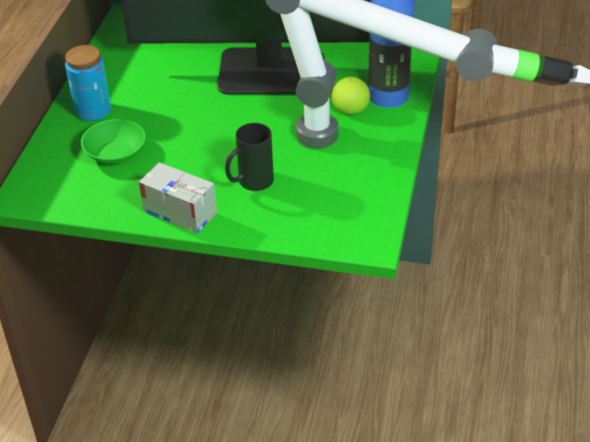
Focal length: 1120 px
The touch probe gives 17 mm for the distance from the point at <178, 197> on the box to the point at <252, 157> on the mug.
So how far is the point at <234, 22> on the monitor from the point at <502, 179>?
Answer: 122 centimetres
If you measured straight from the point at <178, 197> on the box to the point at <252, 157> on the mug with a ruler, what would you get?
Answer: Roughly 17 centimetres. The 17 mm figure must have the wrong number or unit.
